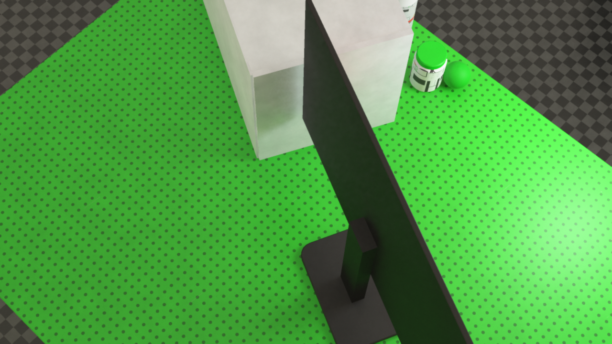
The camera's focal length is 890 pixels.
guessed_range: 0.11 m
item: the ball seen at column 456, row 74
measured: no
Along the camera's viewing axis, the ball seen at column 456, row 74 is 1.78 m out.
